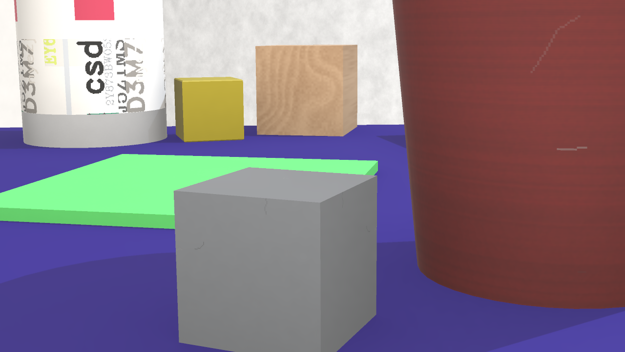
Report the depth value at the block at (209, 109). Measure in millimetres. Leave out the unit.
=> 387
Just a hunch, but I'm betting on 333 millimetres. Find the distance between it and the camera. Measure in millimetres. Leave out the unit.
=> 387
